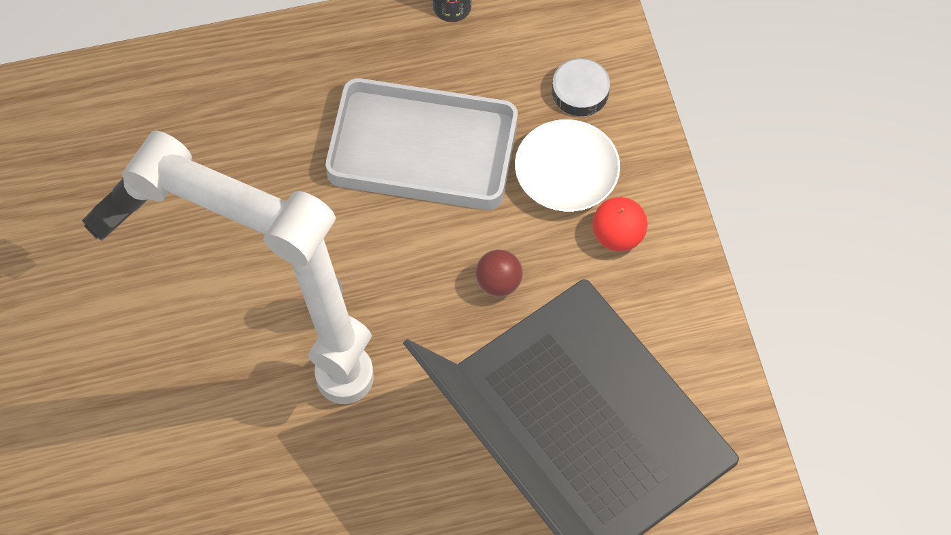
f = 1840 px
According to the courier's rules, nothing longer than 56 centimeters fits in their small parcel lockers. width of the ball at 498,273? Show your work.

Distance from the camera ≈ 255.8 cm
Endpoints: (482, 289), (515, 256)
Size in the image = √((515 - 482)² + (289 - 256)²) = 47 px
Actual size = distance from the camera × size in the image / focal length = 255.8 × 47 / 1840 = 6.5 cm
